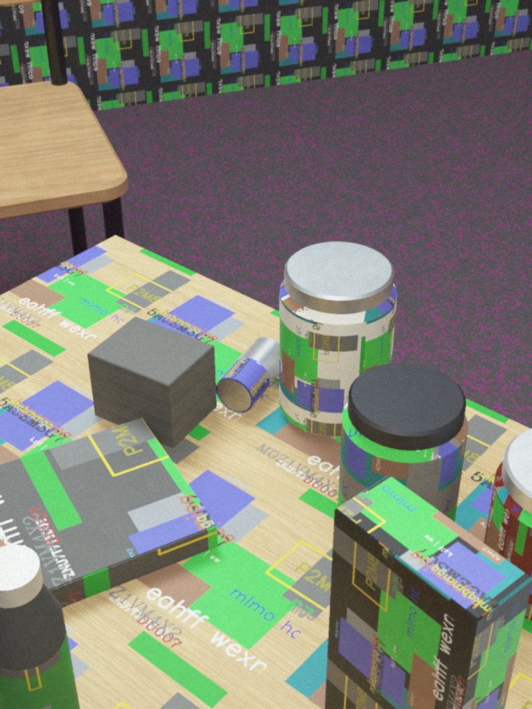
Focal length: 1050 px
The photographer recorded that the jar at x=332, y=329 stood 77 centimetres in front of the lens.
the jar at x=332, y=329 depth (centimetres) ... 77
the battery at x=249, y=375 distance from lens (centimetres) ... 85.1
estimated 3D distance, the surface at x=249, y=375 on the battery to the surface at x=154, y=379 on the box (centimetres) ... 9
